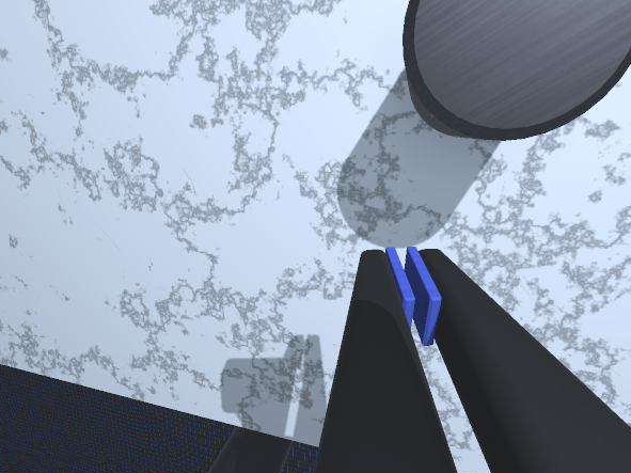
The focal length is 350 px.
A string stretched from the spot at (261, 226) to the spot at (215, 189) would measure 48mm.
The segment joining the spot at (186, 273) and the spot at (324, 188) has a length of 148mm.
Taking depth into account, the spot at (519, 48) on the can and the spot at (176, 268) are 289mm apart.
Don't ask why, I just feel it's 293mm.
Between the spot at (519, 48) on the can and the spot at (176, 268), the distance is 289mm.
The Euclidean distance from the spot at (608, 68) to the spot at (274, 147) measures 194mm.
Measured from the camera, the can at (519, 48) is 115mm away.
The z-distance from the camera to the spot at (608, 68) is 110mm.
